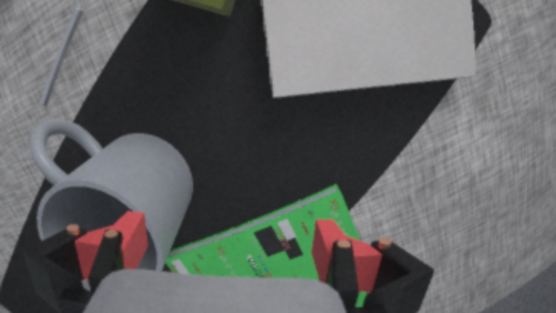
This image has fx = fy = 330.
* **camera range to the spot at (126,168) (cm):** 17
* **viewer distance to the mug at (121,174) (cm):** 16
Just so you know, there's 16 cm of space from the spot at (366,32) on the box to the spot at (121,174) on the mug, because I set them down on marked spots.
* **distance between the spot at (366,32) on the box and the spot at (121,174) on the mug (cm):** 16
